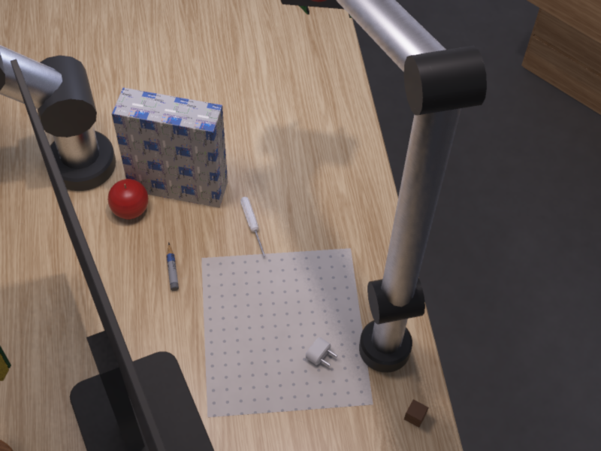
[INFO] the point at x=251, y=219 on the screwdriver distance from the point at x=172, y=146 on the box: 0.191 meters
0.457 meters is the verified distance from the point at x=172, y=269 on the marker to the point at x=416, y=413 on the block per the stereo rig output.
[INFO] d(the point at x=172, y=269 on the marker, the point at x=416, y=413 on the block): 0.457 meters
